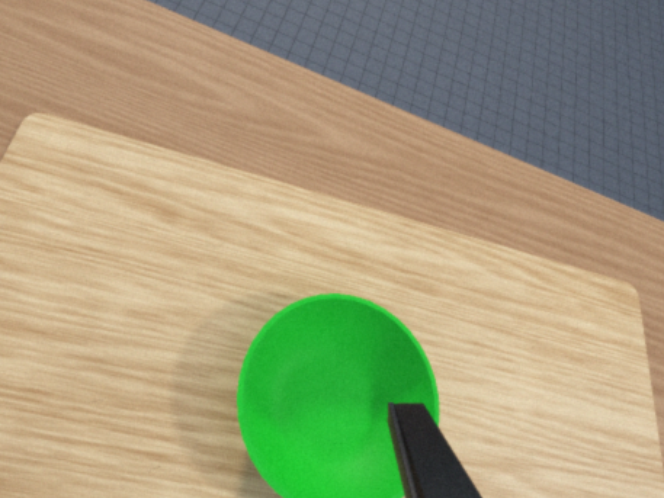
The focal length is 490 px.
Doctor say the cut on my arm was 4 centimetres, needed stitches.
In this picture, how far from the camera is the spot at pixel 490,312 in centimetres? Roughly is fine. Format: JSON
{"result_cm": 36}
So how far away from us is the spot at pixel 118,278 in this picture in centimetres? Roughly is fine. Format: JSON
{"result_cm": 29}
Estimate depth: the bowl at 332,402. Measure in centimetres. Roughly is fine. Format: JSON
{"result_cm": 29}
